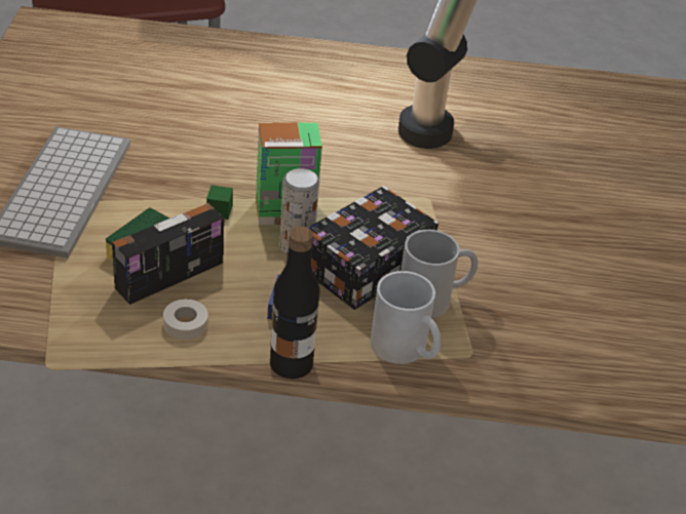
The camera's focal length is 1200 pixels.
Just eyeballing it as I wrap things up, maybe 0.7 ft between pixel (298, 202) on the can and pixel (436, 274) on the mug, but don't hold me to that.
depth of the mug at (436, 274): 5.5 ft
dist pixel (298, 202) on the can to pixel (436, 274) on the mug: 0.8 ft
